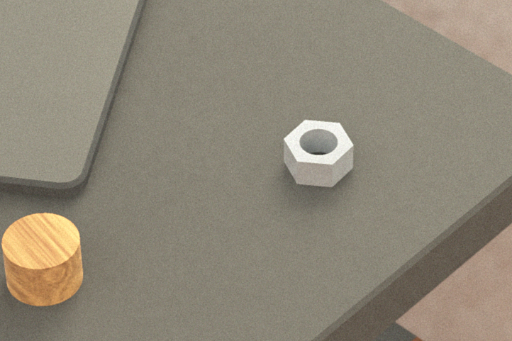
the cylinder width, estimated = 30 mm
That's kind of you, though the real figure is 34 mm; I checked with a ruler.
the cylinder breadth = 34 mm
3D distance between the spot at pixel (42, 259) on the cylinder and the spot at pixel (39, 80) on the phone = 137 mm
